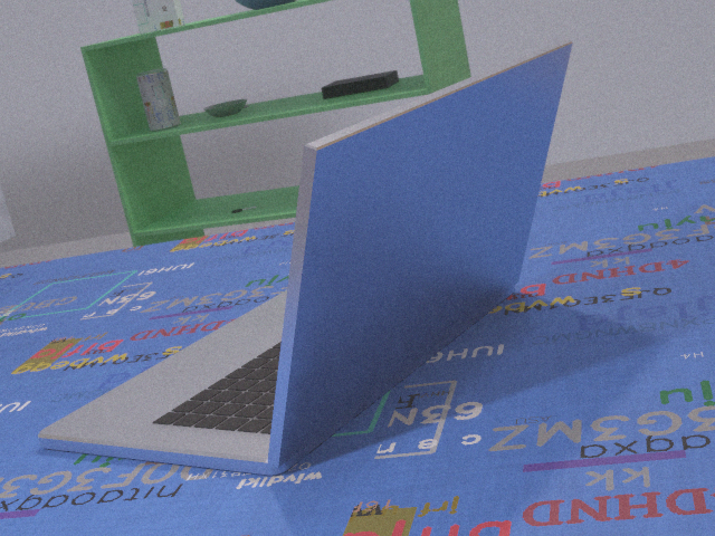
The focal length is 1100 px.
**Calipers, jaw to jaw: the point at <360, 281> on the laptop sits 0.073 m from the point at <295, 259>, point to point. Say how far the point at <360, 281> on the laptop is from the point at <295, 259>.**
0.073 m

